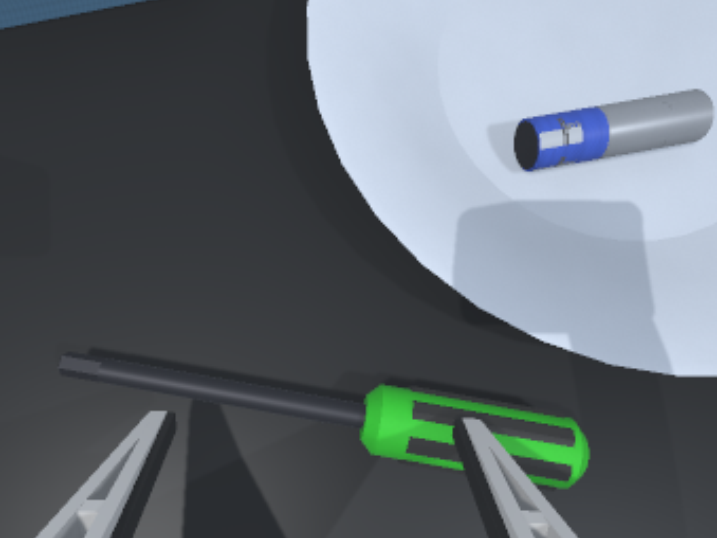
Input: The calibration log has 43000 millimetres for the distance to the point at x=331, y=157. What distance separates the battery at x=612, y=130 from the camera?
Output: About 150 millimetres.
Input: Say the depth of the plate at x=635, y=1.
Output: About 182 millimetres.
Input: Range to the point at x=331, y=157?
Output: 43000 millimetres can't be right. It looks like about 158 millimetres.
